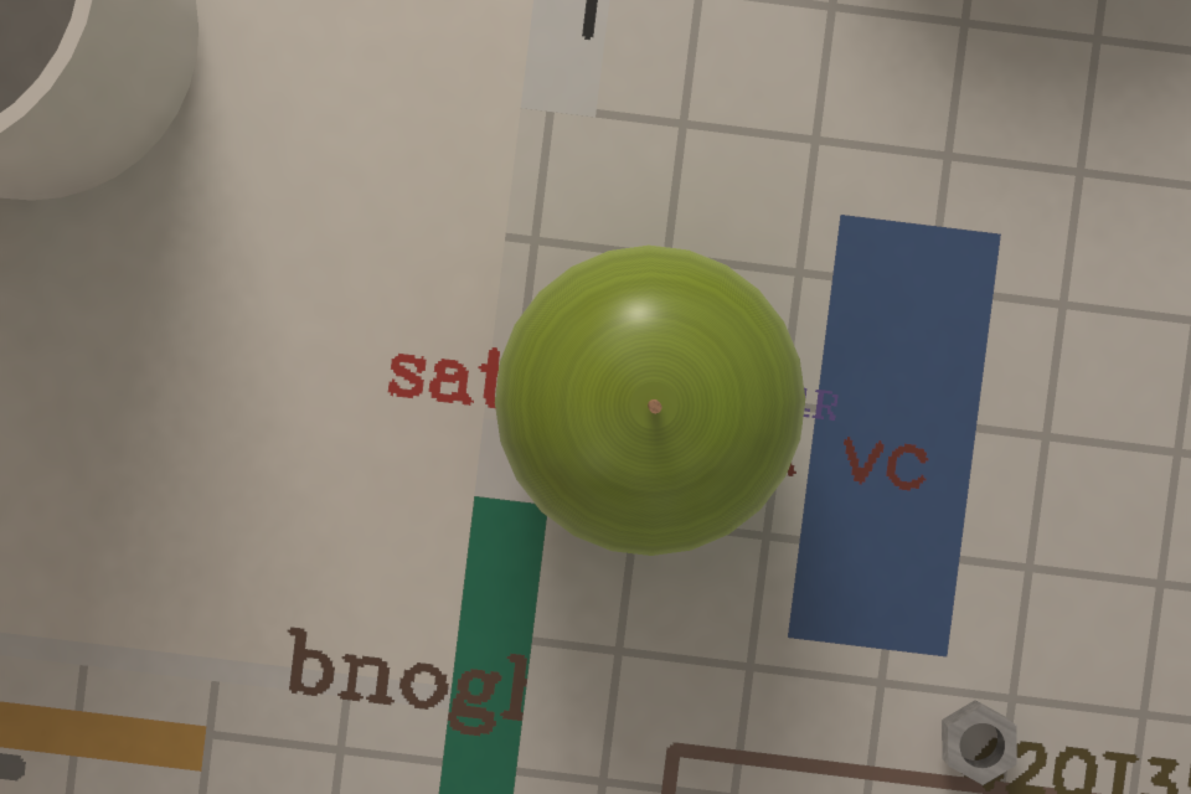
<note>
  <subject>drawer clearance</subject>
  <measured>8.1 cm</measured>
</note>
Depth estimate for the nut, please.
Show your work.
Actual size ~ 2.0 cm
Edge pixels: (942, 722), (1016, 763)
Apparent size = sqrt((1016 - 942)**2 + (763 - 722)**2) = 85 px
Focal length ~ 1990 px
Depth = focal length * actual size / apparent size = 1990 * 2.0 / 85 = 46.8 cm
